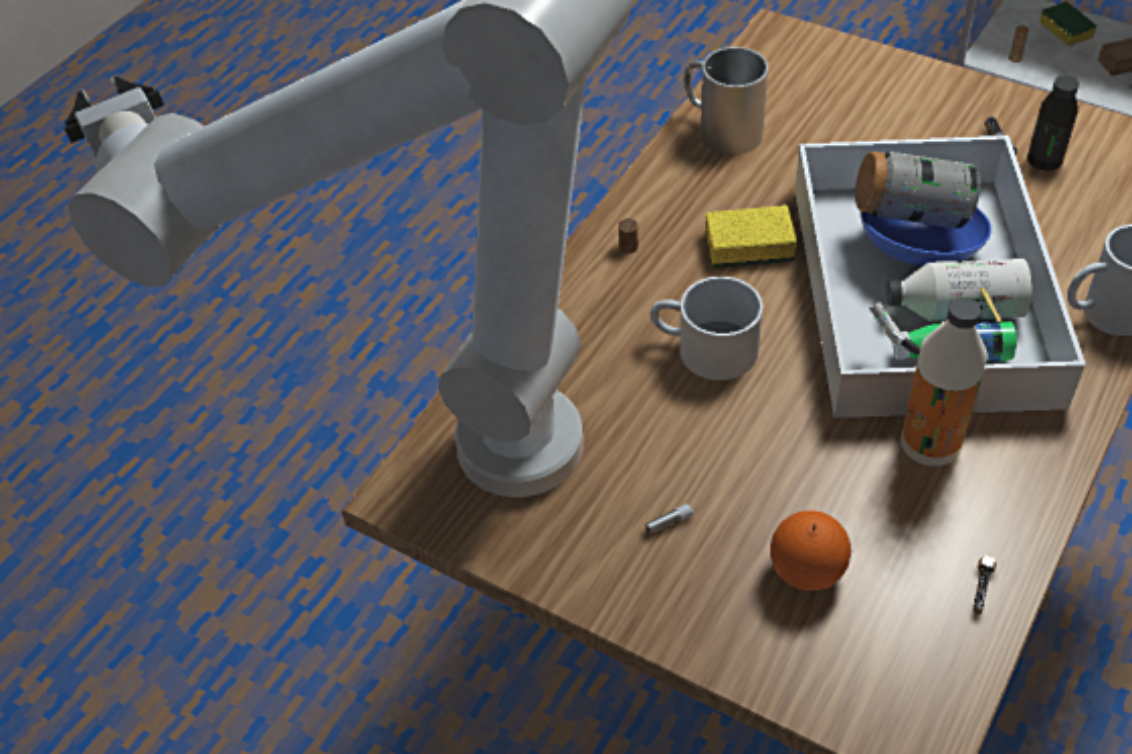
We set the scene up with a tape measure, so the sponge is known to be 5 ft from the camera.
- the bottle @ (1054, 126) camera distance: 5 ft.
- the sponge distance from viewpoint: 5 ft.
